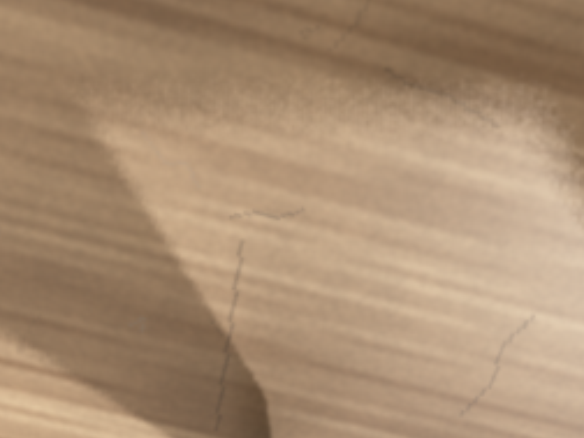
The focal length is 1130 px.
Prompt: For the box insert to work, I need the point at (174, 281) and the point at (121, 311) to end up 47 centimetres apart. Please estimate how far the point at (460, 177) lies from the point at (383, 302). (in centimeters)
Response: 1.4

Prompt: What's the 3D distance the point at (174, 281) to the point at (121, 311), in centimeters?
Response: 0.6

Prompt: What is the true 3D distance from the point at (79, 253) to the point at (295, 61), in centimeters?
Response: 2.5

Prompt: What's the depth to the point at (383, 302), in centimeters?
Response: 9.5

